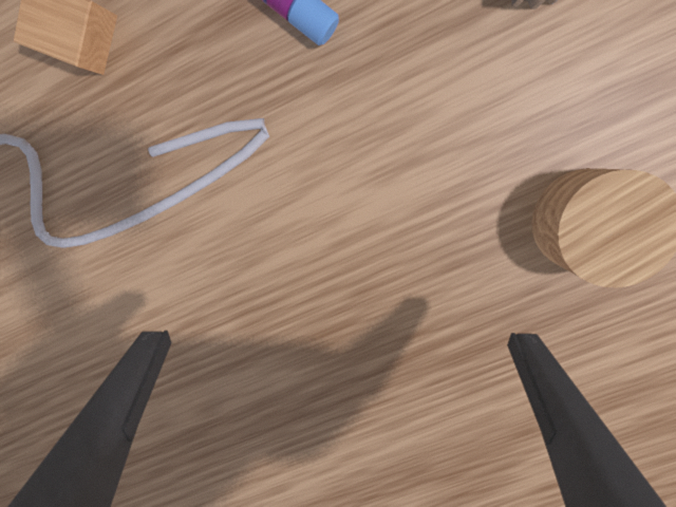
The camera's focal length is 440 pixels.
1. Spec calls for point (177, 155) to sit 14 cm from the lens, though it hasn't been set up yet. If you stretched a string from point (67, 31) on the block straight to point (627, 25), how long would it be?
Approximately 17.9 cm.
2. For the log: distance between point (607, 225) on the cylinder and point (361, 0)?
Approximately 10.6 cm.
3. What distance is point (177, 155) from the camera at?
Approximately 16.2 cm.
